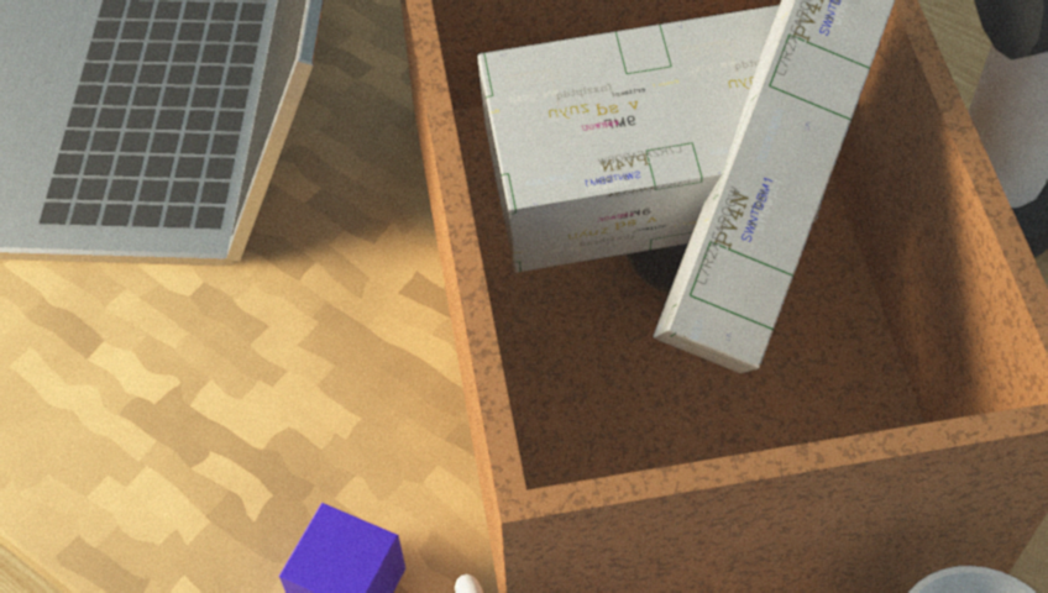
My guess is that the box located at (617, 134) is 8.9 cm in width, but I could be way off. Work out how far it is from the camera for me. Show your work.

Real size ≈ 12.1 cm
Edge pixels: (493, 163), (738, 124)
Apparent size = sqrt((738 - 493)^2 + (163 - 124)^2) = 248 px
Focal length ≈ 1470 px
Depth = focal length * real size / apparent size = 1470 * 12.1 / 248 = 71.7 cm
